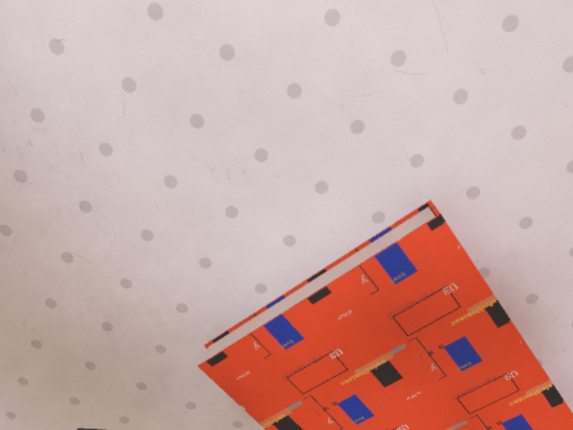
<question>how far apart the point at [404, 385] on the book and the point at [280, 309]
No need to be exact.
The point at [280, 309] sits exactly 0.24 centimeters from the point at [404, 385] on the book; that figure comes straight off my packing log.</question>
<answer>0.24 centimeters can't be right. It looks like about 8 centimeters.</answer>
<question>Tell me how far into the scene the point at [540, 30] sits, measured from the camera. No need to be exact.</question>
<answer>19 centimeters</answer>
